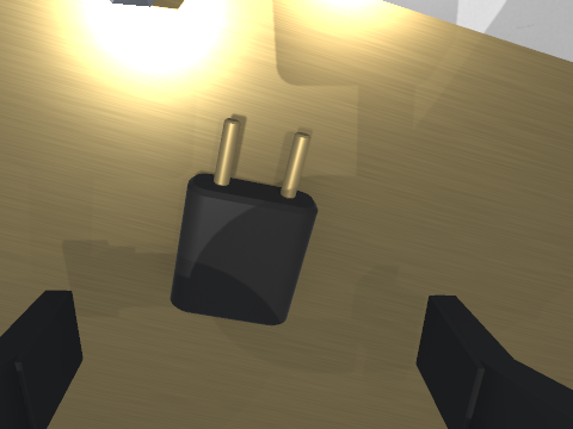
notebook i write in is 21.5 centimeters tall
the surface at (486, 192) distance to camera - 13.8 centimeters
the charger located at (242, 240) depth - 12 centimeters
